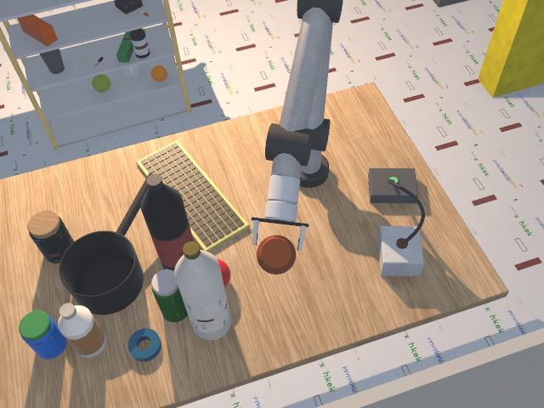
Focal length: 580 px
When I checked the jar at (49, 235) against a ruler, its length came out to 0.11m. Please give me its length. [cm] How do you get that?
Real size ≈ 11.0 cm (your figure)
There's nothing to calculate: the length is 11.0 cm.
